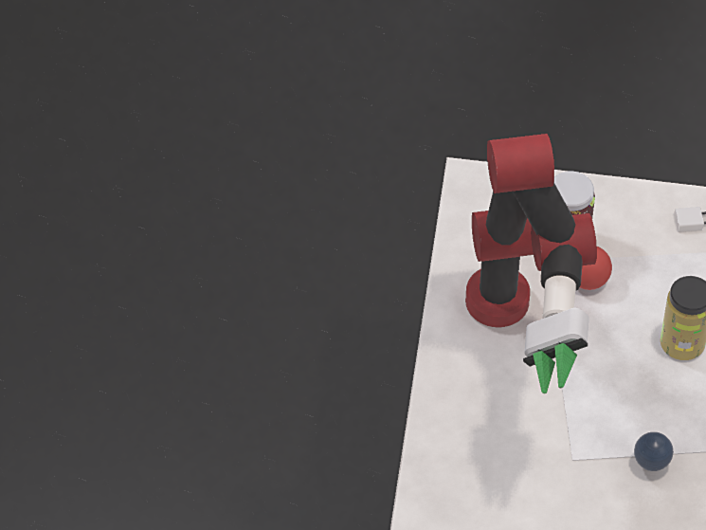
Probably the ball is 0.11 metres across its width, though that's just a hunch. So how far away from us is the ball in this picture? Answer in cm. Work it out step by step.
Real size ≈ 5.5 cm
Edge pixels: (639, 437), (667, 465)
Apparent size = √((667 − 639)² + (465 − 437)²) = 40 px
Focal length ≈ 2640 px
Distance = focal length × real size ÷ apparent size = 2640 × 5.5 ÷ 40 = 363.0 cm
